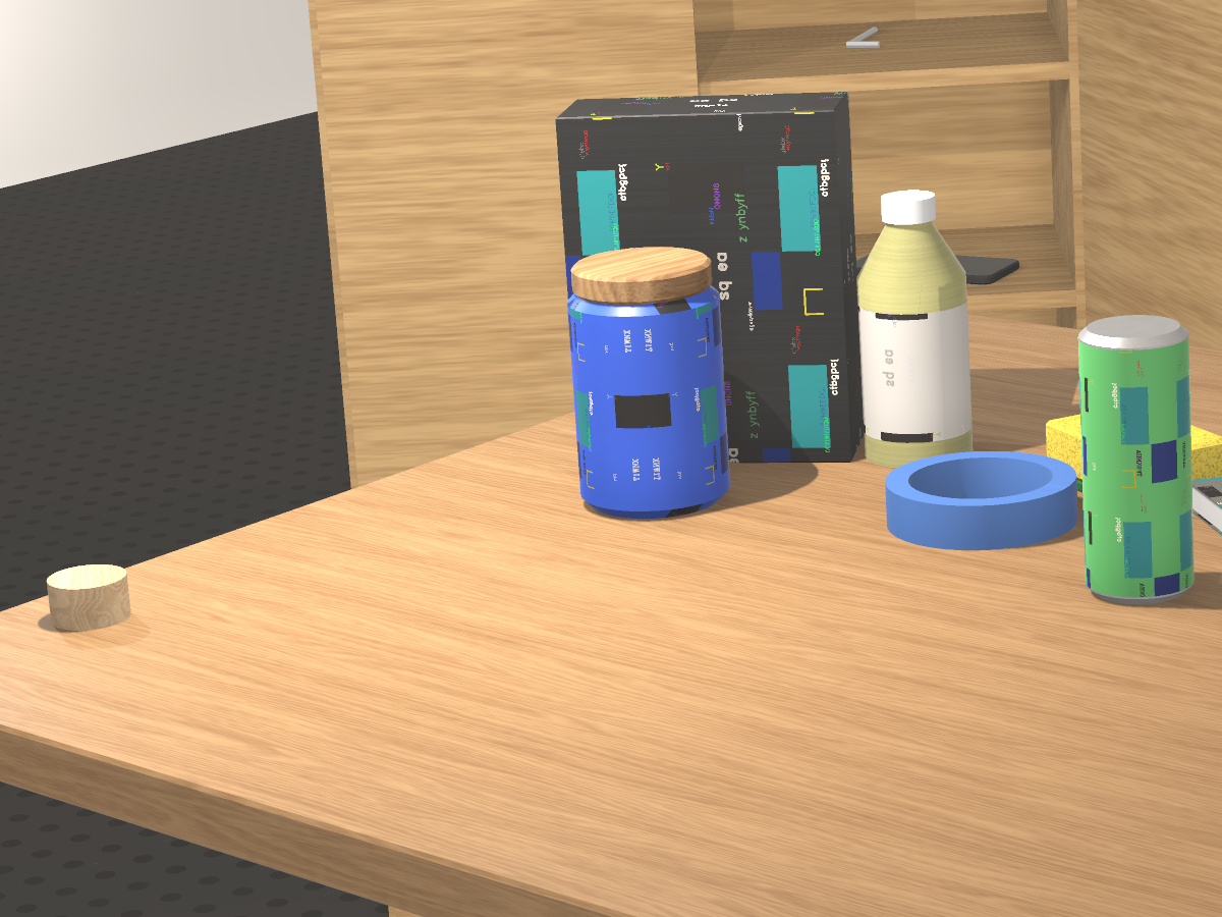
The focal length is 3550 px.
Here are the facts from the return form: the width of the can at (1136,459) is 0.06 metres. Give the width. 0.06 metres
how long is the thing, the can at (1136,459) Around 0.16 metres
